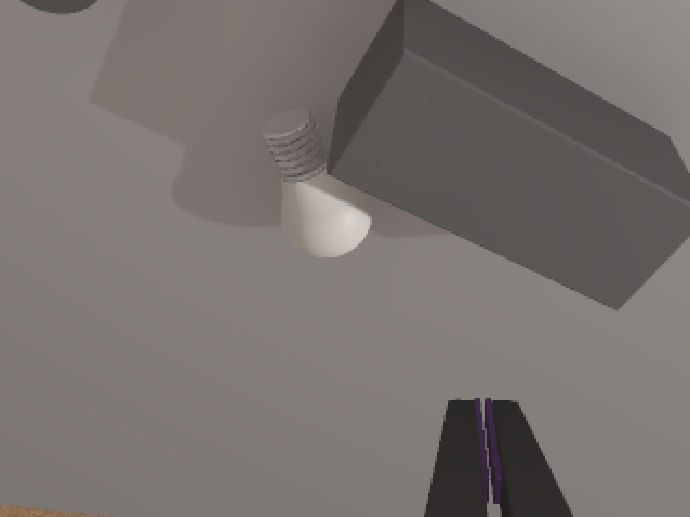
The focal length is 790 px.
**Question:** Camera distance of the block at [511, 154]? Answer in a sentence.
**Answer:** The scene depth at the block at [511, 154] is 208 mm.

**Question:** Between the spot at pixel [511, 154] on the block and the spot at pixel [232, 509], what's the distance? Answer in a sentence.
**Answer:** In the real scene, the spot at pixel [511, 154] on the block and the spot at pixel [232, 509] are separated by 254 mm, point to point.

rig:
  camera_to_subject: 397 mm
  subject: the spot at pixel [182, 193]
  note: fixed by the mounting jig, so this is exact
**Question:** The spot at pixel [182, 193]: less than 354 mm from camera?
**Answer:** No

